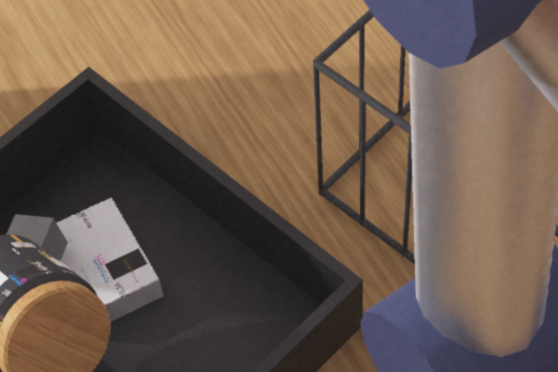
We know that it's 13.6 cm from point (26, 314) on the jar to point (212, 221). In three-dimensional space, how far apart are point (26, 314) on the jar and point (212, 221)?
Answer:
It's 13.6 cm, as stated.
